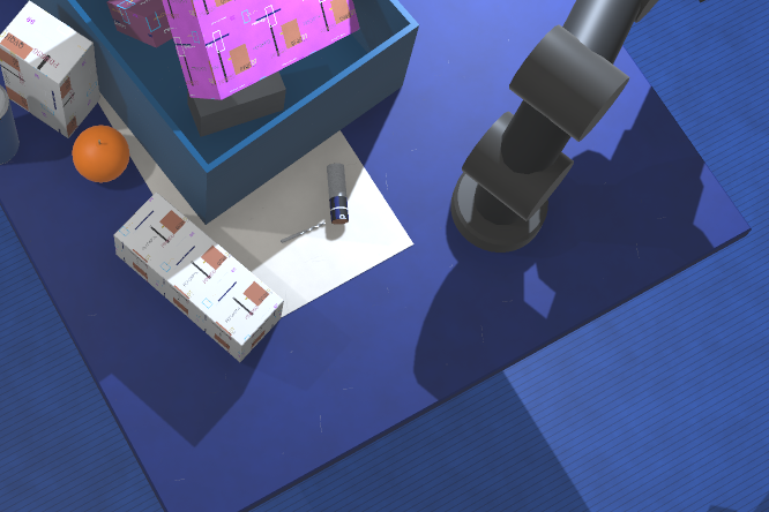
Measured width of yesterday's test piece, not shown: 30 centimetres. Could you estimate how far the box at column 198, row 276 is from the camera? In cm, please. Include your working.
True span ≈ 8.5 cm
Opposite edges: (173, 304), (221, 248)
Span in the image = √((221 − 173)² + (304 − 248)²) = 74 px
Focal length ≈ 1750 px
Depth = focal length × true span / span in the image = 1750 × 8.5 / 74 = 201.0 cm
